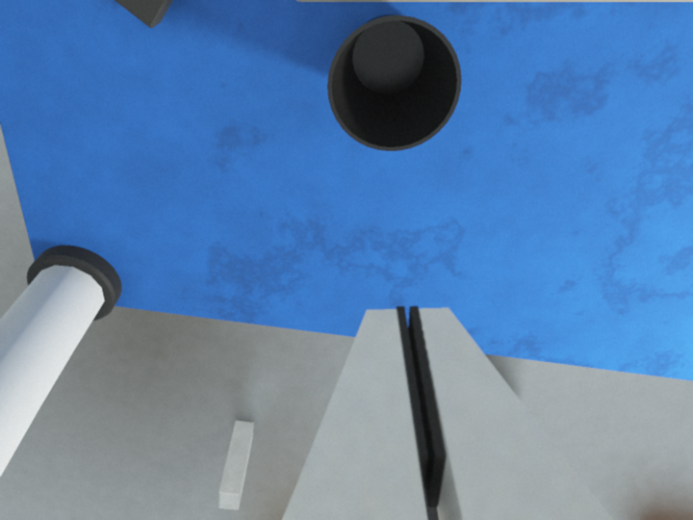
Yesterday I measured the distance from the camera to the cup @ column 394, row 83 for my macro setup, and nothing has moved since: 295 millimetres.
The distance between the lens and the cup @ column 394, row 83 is 295 millimetres.
